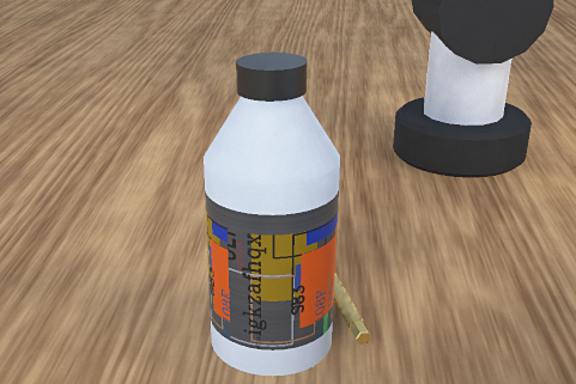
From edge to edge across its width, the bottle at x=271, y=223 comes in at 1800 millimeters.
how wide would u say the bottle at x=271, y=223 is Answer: Roughly 58 millimeters. The 1800 millimeters figure must have the wrong number or unit.
